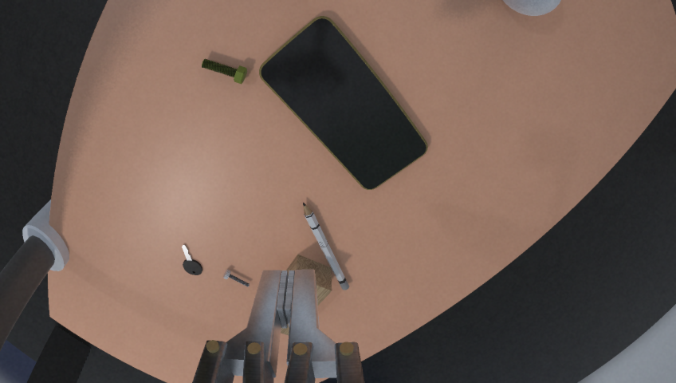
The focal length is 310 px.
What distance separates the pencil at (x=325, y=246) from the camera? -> ~32.7 centimeters.
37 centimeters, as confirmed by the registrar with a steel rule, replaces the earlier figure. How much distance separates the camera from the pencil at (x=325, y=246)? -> 37 centimeters.
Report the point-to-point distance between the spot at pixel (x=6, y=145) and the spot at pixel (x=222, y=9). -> ~173.2 centimeters.
